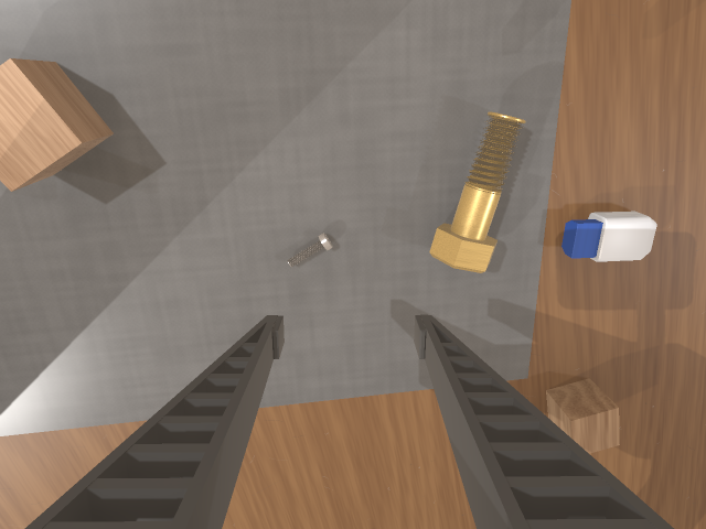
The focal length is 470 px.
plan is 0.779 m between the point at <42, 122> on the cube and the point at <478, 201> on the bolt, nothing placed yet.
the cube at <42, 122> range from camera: 0.191 m.
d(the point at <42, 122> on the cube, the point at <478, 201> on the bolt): 0.198 m.
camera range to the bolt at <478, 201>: 0.24 m.
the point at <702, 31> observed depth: 0.247 m.
